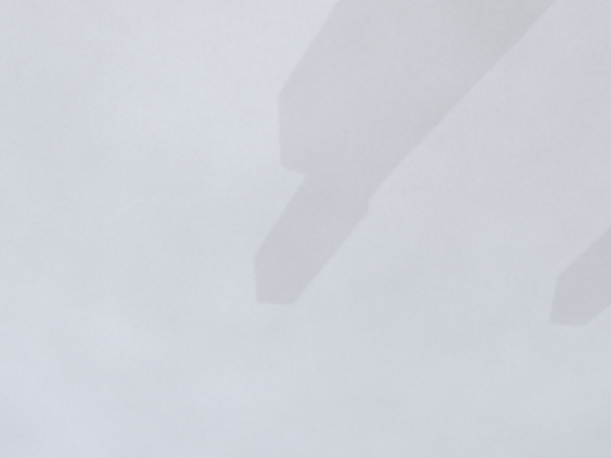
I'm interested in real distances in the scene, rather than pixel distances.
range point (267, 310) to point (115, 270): 37 mm.
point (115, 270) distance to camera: 171 mm.
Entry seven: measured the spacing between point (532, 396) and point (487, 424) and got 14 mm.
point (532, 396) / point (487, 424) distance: 14 mm.
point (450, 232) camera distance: 160 mm.
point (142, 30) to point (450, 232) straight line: 77 mm.
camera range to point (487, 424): 182 mm.
